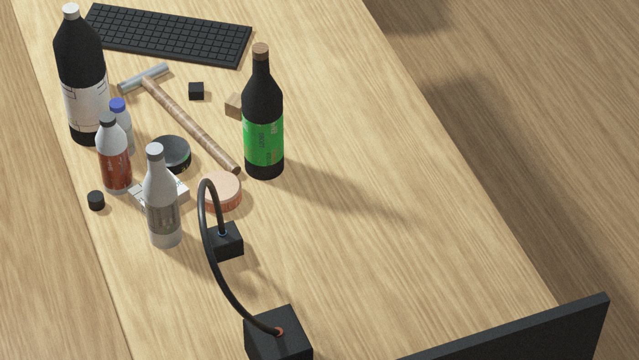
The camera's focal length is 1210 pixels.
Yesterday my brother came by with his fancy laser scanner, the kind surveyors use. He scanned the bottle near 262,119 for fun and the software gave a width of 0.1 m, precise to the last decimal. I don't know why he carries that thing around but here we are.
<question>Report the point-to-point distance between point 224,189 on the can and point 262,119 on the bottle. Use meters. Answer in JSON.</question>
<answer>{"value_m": 0.21}</answer>
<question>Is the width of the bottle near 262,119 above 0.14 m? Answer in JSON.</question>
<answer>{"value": false}</answer>
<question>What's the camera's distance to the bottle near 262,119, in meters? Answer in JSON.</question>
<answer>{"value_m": 2.94}</answer>
